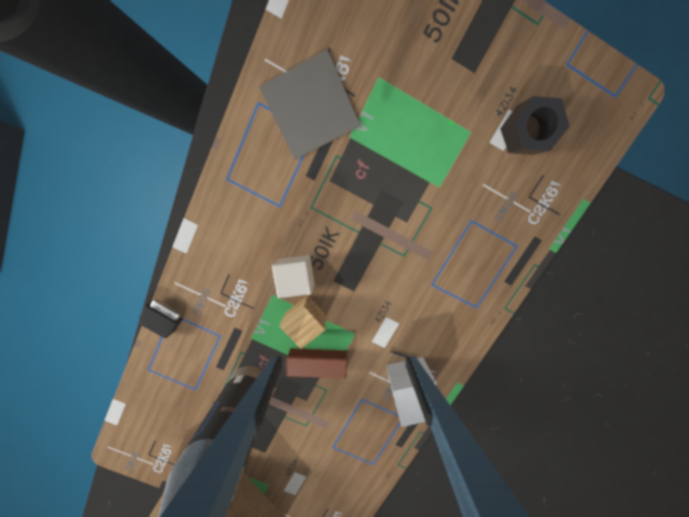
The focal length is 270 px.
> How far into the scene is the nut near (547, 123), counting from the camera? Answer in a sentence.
The nut near (547, 123) sits 22 centimeters from the camera.
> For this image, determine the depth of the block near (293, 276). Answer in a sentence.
The block near (293, 276) is at a depth of 22.6 centimeters.
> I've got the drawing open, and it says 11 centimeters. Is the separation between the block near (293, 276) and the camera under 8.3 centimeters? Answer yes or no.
No.
